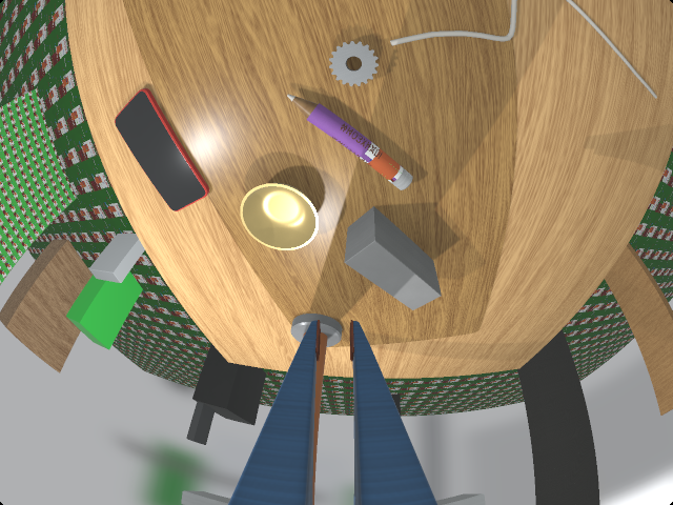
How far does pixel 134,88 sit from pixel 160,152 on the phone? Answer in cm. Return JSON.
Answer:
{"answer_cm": 8.6}
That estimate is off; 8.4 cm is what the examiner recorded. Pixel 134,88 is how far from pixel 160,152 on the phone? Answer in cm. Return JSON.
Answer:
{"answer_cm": 8.4}
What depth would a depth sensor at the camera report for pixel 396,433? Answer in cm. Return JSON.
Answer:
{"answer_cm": 6.8}
